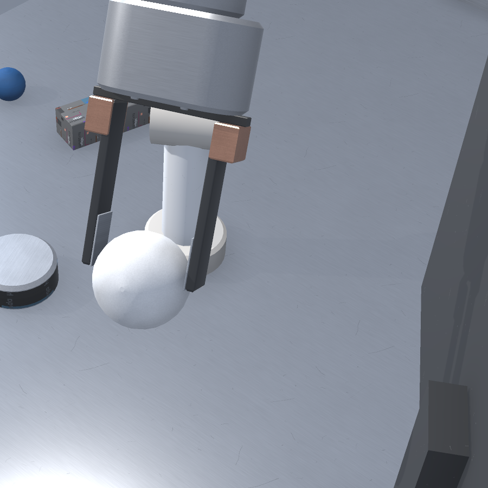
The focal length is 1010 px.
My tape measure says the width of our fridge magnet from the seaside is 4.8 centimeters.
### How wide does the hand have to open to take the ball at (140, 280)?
6.1 centimeters.

